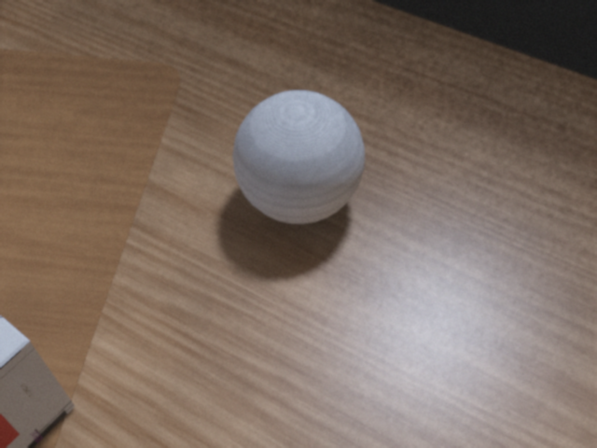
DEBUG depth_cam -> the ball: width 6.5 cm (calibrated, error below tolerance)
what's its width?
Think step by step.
Actual size = 6.5 cm (your figure)
Answer: 6.5 cm
